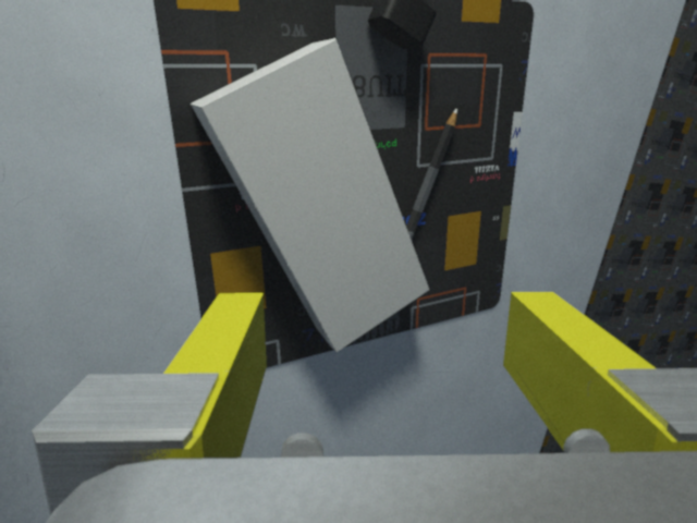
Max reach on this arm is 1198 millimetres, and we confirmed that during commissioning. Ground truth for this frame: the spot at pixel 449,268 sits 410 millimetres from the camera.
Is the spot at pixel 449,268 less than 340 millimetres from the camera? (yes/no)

no

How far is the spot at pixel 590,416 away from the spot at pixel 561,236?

Straight-line distance, the spot at pixel 590,416 to the spot at pixel 561,236: 439 millimetres.

